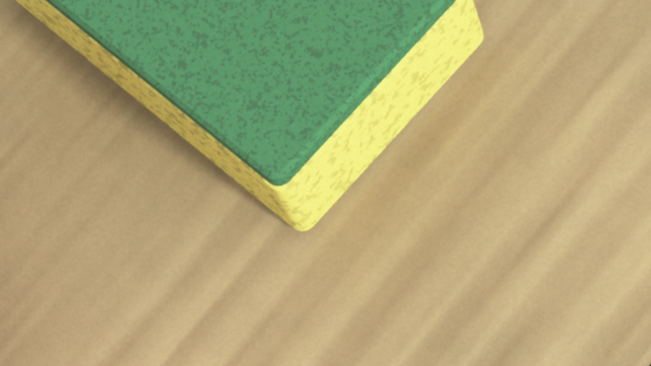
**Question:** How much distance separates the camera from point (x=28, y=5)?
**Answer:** Around 73 centimetres.

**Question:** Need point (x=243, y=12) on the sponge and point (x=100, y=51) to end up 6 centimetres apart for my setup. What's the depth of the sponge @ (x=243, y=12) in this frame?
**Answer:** Roughly 69 centimetres from the viewpoint.

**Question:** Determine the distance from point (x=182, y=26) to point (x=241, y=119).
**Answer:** Somewhere around 3 centimetres.

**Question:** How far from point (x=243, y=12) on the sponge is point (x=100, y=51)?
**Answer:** About 4 centimetres apart.

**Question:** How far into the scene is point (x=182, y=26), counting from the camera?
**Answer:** 69 centimetres, roughly.

